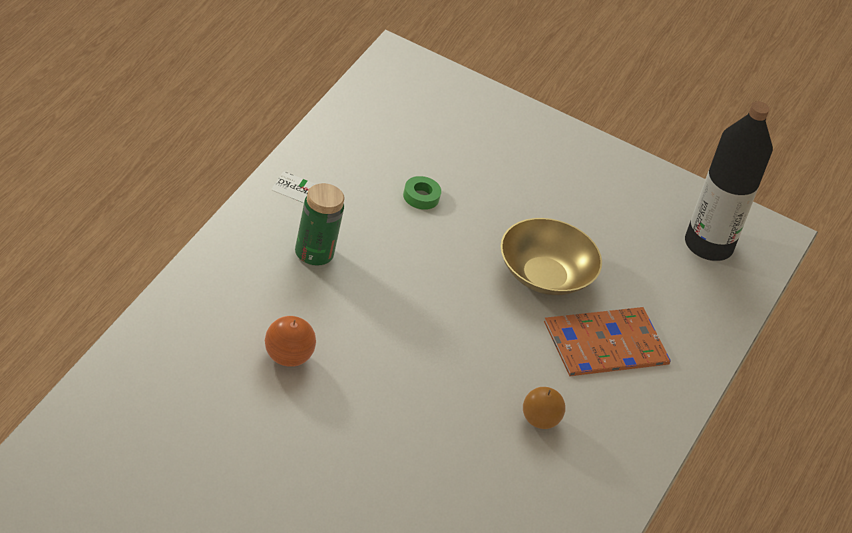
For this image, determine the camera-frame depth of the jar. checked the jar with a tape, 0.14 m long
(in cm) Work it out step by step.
True span ≈ 14.0 cm, as given
Edge pixels: (312, 264), (328, 183)
Span in pixels = √((328 - 312)² + (264 - 183)²) = 83 px
Focal length ≈ 2250 px
Distance from the camera = focal length · true span / span in pixels = 2250 · 14.0 / 83 = 379.5 cm
